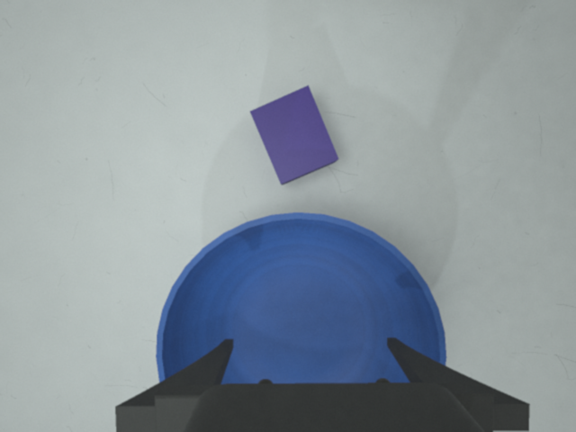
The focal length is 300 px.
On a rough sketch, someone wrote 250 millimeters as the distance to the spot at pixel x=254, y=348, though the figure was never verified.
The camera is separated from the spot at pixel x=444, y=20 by 167 millimeters.
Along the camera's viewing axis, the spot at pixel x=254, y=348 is 178 millimeters out.
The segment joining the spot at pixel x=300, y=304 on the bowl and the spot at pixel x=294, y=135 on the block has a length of 94 millimeters.
